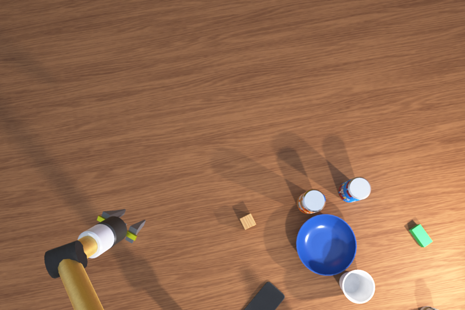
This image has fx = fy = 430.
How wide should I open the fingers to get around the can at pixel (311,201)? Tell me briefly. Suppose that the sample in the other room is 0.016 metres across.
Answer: Roughly 0.06 metres.
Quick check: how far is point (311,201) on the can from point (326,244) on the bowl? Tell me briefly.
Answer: 0.18 metres or so.
